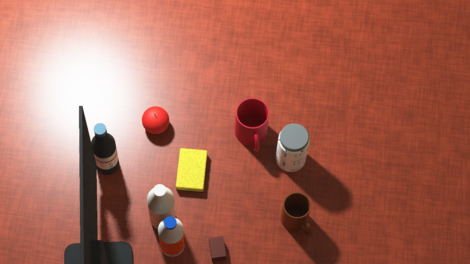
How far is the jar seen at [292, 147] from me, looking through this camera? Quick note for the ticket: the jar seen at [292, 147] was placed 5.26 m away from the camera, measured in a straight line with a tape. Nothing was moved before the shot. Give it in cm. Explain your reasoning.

Depth = 526.0 cm (as stated)
So the depth is 526.0 cm.
